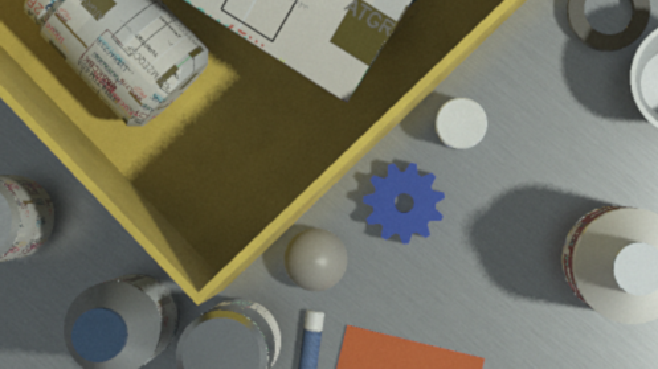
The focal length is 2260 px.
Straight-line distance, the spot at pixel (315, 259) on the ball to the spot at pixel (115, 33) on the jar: 19 centimetres.
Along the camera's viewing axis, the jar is 137 centimetres out.
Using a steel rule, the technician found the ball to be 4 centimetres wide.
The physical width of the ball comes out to 4 centimetres.
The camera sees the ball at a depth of 145 centimetres.
